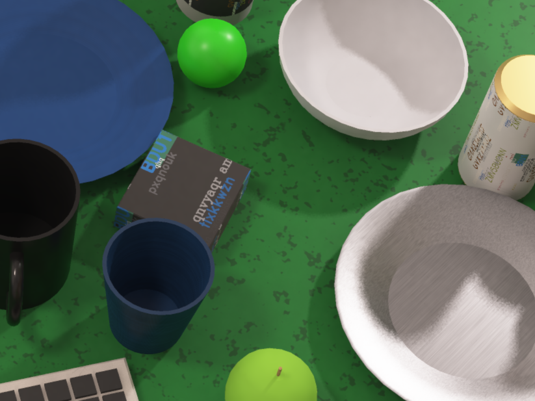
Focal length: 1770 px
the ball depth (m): 1.42
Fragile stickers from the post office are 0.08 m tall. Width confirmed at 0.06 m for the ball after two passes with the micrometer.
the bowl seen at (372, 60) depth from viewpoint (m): 1.64
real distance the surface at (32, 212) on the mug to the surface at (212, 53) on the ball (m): 0.21
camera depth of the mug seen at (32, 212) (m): 1.48
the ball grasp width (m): 0.06
